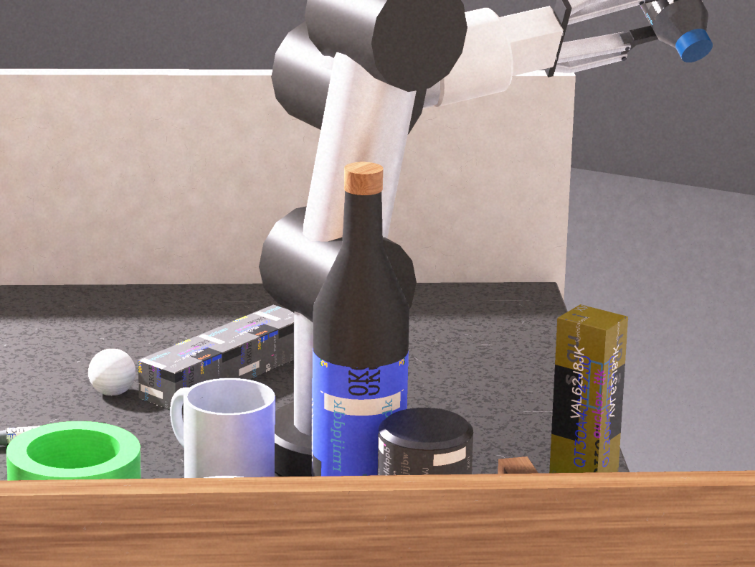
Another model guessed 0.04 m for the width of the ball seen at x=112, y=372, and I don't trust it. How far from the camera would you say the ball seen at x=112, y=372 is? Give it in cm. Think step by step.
Physical size ~ 4.2 cm
Edge pixels: (88, 372), (135, 372)
Size in pixels = 135 - 88 = 47 px
Focal length ~ 2300 px
Depth = focal length * physical size / size in pixels = 2300 * 4.2 / 47 = 205.5 cm
